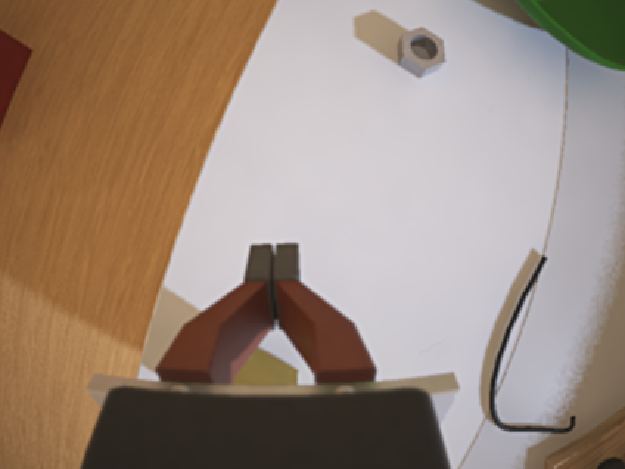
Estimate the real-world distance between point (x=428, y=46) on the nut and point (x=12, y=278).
Estimated: 1415 mm.

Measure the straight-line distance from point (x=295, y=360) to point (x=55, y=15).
The distance is about 1537 mm.

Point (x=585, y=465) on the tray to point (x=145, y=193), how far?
1100 mm or so.

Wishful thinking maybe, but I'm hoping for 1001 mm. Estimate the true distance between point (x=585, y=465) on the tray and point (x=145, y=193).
Looks like 1100 mm.

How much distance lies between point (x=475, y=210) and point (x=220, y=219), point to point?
Looks like 147 mm.

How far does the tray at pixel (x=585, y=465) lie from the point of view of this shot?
Looks like 198 mm.

